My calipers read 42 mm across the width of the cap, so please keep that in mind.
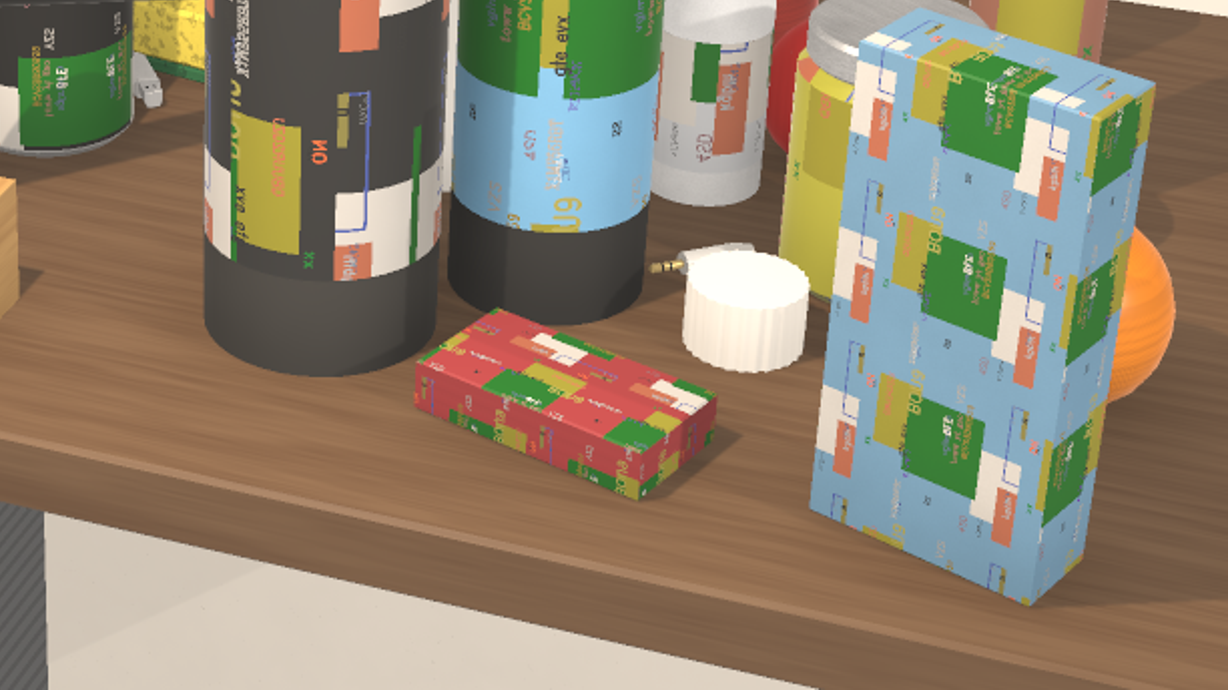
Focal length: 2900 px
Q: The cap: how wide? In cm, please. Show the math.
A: Real size: about 4.2 cm (given)
Answer: 4.2 cm
